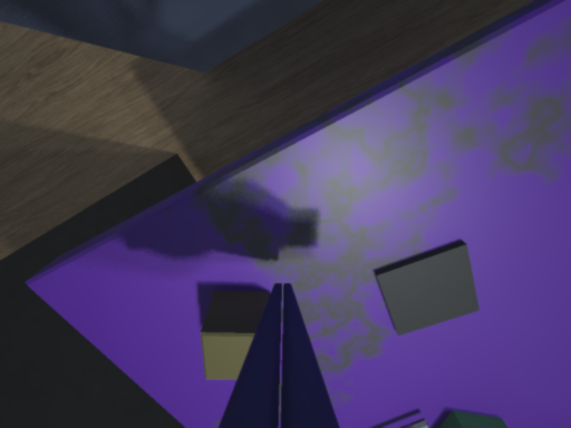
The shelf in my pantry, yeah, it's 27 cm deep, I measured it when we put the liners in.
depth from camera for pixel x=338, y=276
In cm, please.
15.6

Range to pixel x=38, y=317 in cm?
36.8

